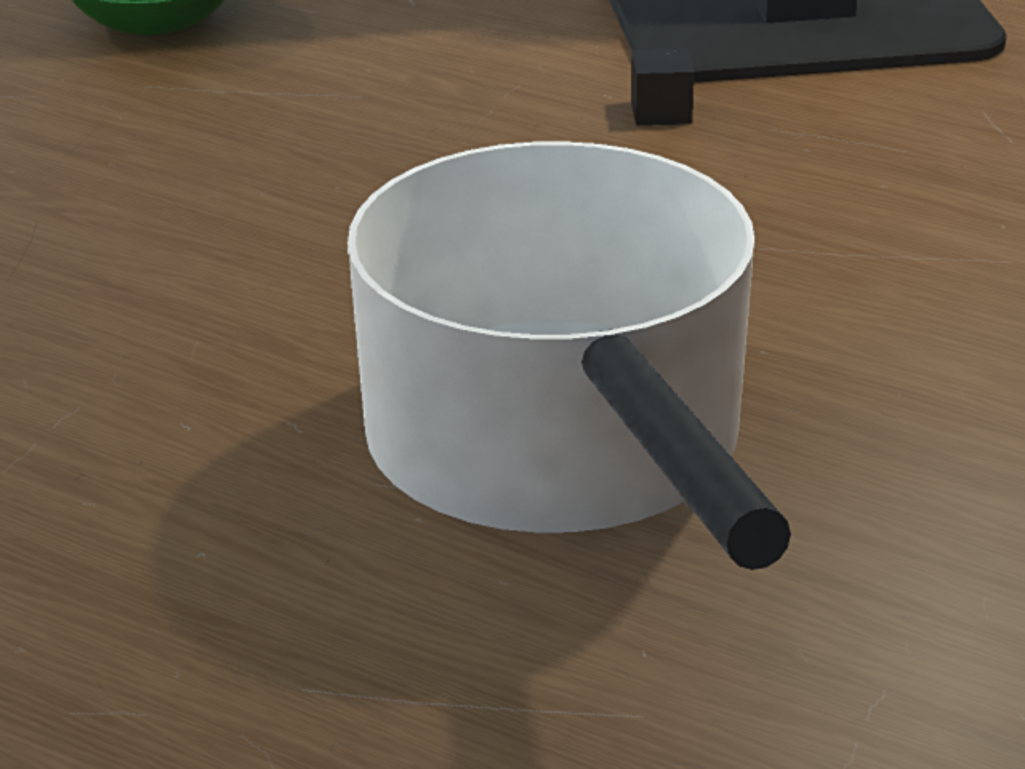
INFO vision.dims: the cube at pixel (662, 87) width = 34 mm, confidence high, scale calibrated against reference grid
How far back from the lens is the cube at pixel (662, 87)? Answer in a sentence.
The depth is 1227 mm.
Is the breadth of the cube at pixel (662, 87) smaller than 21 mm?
nope
